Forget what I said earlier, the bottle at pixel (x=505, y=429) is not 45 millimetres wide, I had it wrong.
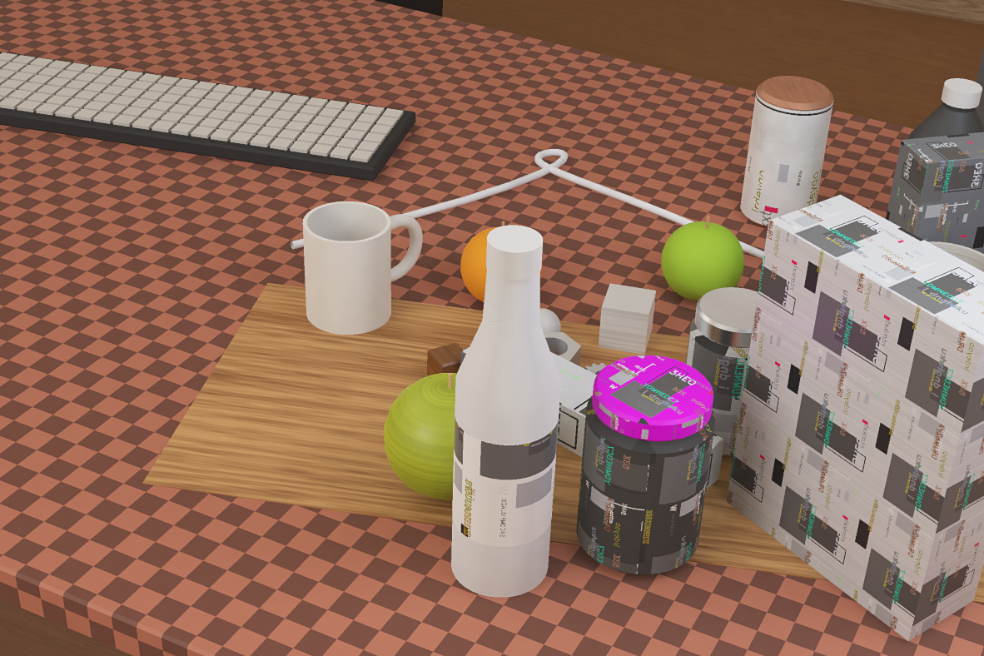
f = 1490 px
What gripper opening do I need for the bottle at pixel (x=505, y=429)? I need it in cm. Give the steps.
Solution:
Depth: about 84.4 cm
Endpoints: (454, 410), (558, 413)
Apparent size = sqrt((558 - 454)^2 + (413 - 410)^2) = 104 px
True size = depth * apparent size / focal length = 84.4 * 104 / 1490 = 5.9 cm
